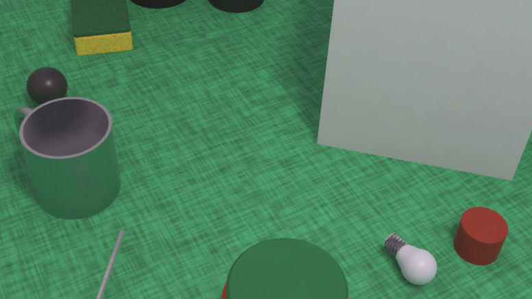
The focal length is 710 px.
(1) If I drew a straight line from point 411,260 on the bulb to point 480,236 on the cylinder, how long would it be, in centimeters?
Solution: 7 cm
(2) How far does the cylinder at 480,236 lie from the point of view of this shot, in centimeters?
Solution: 62 cm
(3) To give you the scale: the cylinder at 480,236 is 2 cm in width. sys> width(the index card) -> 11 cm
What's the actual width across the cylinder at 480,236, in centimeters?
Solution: 2 cm
